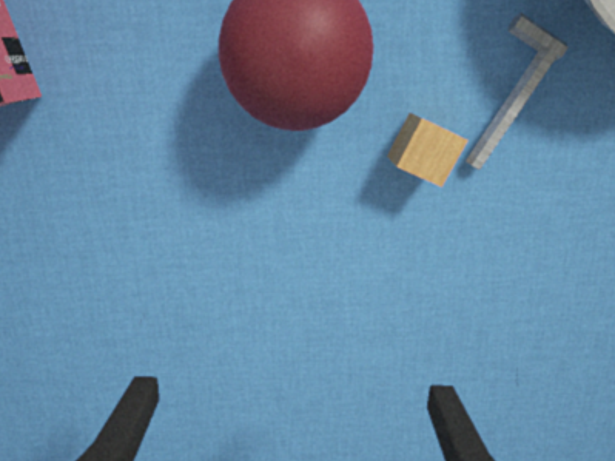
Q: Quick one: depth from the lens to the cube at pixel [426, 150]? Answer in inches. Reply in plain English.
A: Maybe 9.3 inches.
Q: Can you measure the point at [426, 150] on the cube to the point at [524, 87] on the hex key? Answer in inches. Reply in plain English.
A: About 2.4 inches, straight-line.
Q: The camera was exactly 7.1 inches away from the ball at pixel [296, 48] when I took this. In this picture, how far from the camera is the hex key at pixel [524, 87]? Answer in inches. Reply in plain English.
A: 9.7 inches.
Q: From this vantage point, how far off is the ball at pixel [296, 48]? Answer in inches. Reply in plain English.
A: I'll go with the given 7.1 inches.
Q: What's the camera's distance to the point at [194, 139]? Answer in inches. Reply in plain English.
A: The camera is 10.1 inches from the point at [194, 139].
